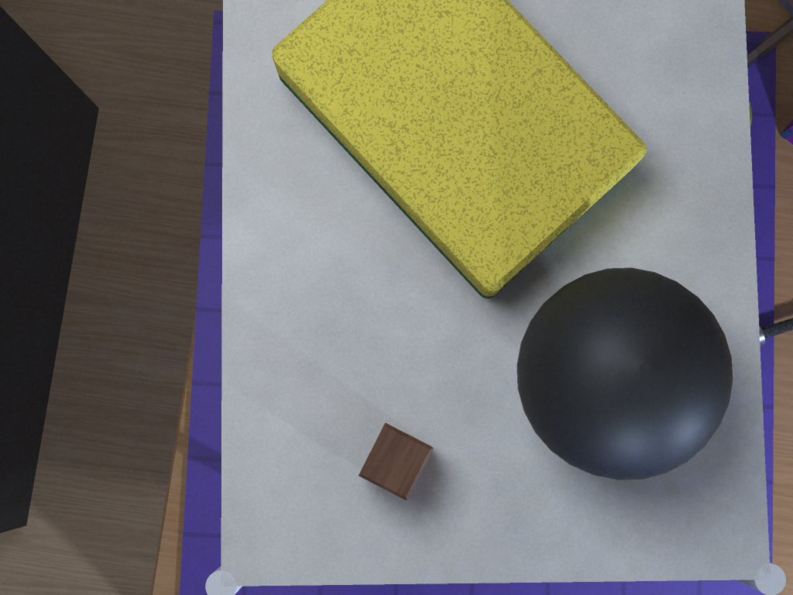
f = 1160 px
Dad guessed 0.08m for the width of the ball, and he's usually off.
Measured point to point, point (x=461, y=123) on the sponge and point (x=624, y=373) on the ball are 0.1m apart.
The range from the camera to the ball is 0.33m.
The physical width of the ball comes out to 0.06m.
